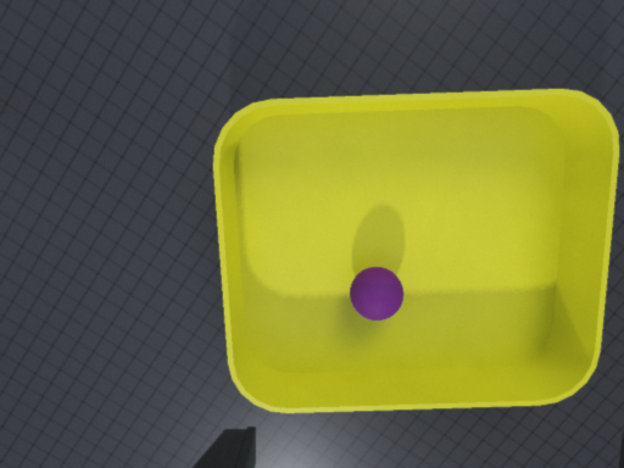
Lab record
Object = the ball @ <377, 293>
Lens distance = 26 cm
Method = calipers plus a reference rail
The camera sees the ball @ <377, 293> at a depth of 26 cm.
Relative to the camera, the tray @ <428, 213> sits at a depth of 29 cm.
